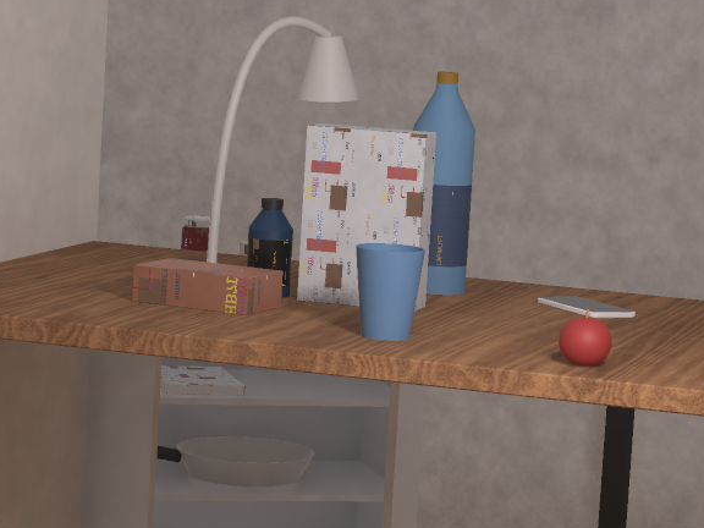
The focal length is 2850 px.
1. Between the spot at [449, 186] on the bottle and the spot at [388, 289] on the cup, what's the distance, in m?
0.5 m
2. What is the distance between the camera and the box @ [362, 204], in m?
3.83 m
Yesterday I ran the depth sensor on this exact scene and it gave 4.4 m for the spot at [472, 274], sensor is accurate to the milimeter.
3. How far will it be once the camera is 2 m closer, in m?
2.4 m
